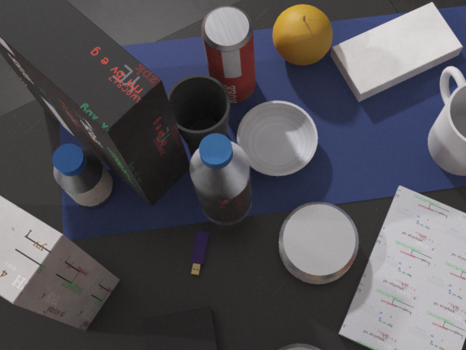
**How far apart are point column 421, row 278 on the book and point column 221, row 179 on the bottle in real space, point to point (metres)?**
0.253 m.

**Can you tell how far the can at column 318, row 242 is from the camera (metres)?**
0.699 m.

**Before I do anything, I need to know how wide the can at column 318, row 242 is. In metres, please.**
0.084 m.

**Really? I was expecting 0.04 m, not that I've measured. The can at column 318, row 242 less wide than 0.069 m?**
No.

